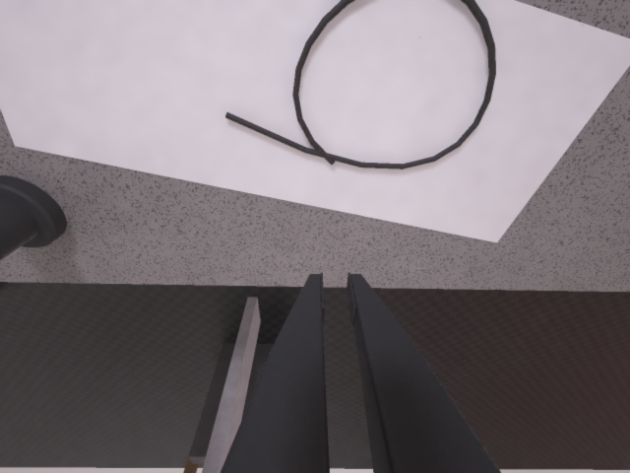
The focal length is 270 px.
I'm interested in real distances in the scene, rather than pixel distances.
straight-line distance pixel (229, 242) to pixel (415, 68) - 288 millimetres
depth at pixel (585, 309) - 1825 millimetres
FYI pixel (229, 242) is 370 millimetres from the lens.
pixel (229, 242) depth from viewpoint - 370 millimetres
